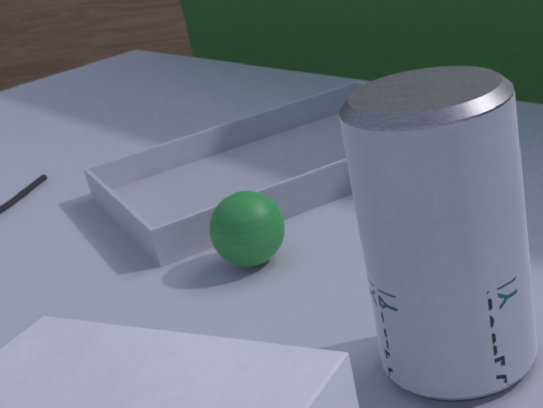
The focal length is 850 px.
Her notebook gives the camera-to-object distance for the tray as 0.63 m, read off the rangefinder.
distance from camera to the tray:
0.63 m
